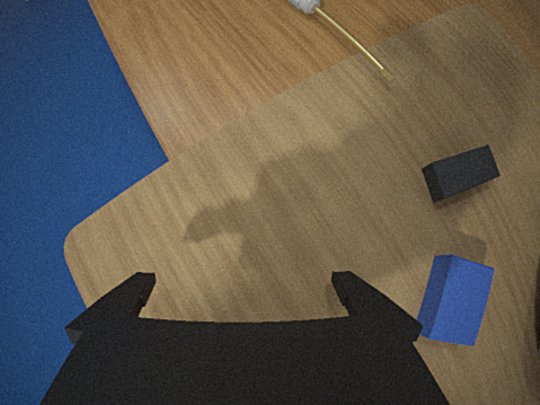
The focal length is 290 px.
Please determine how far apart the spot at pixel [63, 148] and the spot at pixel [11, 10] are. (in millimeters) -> 1779
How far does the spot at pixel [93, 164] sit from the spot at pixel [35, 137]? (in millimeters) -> 439
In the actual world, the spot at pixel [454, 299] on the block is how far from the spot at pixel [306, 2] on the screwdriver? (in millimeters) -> 213
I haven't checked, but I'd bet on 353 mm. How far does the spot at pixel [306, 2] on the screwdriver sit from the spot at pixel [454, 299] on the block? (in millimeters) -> 213
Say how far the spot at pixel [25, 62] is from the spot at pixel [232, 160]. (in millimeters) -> 1926
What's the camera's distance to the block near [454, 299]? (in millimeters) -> 129
